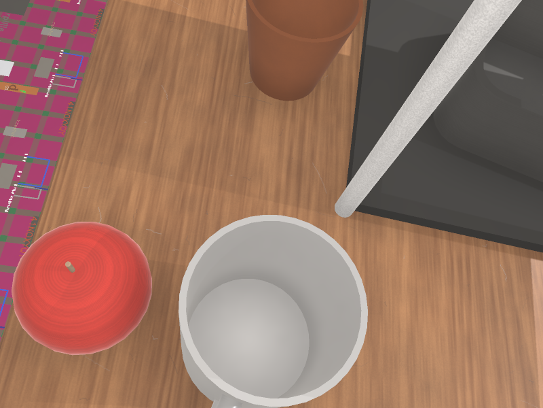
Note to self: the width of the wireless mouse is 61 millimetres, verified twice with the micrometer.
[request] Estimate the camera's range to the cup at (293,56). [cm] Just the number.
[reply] 32
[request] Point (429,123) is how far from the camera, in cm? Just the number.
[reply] 37.7
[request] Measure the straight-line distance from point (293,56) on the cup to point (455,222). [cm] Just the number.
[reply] 16.1
